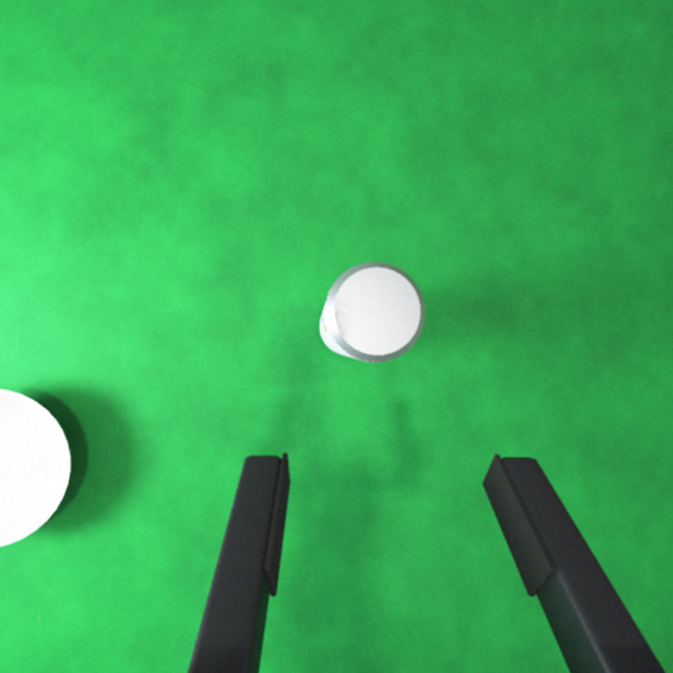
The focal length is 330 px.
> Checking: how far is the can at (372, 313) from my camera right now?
0.167 m
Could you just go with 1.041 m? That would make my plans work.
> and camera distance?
0.167 m
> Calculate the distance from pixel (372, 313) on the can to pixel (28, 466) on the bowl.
0.32 m
